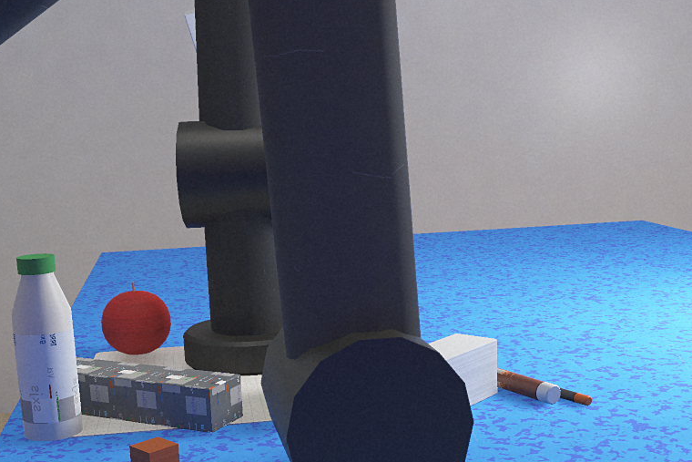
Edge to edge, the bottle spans 4.7 centimeters.
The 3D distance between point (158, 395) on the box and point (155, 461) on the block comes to 13.3 centimeters.
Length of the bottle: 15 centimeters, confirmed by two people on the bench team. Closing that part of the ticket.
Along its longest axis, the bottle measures 15 centimeters.
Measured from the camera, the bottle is 77.5 centimeters away.
